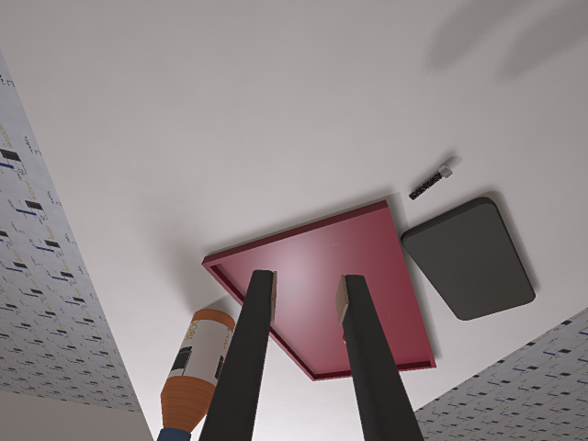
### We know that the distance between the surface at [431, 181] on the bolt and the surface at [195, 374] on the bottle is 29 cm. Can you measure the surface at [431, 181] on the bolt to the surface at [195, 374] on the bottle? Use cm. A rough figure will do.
That's given as 29 cm.

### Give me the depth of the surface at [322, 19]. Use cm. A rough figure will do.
14 cm from the camera.

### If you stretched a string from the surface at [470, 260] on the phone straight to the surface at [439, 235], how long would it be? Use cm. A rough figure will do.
5 cm

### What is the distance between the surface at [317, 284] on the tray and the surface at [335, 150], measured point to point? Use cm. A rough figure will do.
I get 15 cm.

